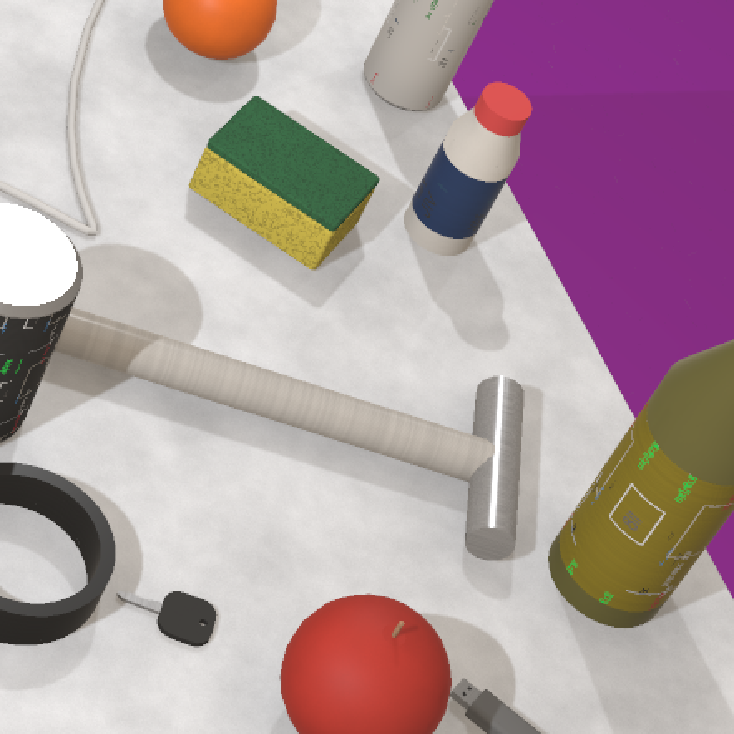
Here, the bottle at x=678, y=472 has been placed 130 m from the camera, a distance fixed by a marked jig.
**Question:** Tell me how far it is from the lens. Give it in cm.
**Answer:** Roughly 131 cm. The 130 m figure must have the wrong number or unit.

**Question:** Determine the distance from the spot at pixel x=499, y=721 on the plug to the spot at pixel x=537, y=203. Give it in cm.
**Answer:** Around 177 cm.

